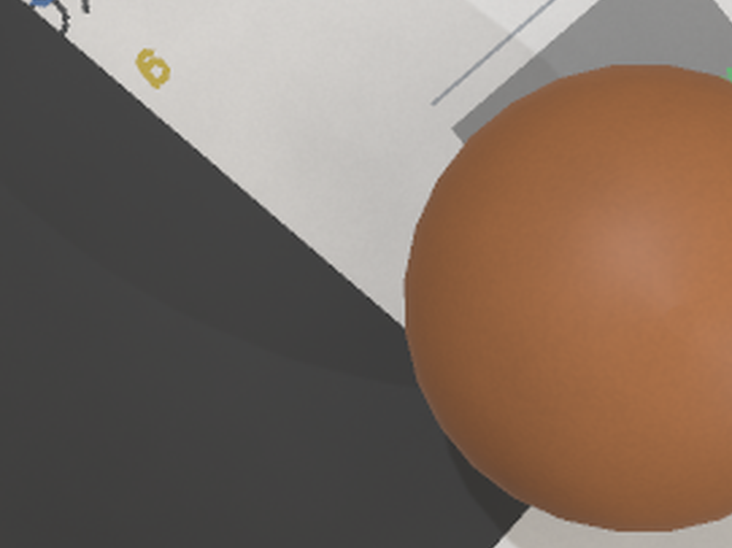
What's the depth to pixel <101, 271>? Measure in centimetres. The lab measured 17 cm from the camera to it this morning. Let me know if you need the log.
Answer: 17
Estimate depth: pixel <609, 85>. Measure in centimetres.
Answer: 12.1
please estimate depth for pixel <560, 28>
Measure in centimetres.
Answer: 16.3
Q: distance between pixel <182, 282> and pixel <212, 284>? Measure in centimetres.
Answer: 0.5
